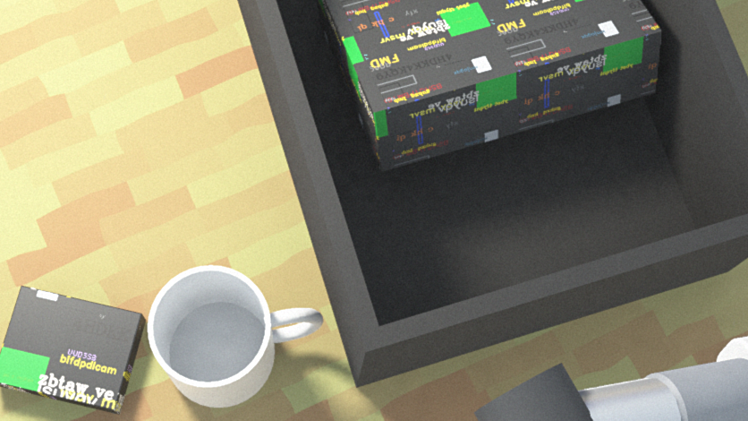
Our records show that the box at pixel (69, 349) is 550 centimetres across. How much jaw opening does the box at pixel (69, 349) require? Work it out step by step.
550 centimetres can't be right, so I'll go by the picture.
Distance ~ 95.4 cm
Opposite edges: (5, 334), (132, 364)
Size in pixels = sqrt((132 - 5)**2 + (364 - 334)**2) = 130 px
Focal length ~ 1330 px
Physical size = distance * size in pixels / focal length = 95.4 * 130 / 1330 = 9.3 cm
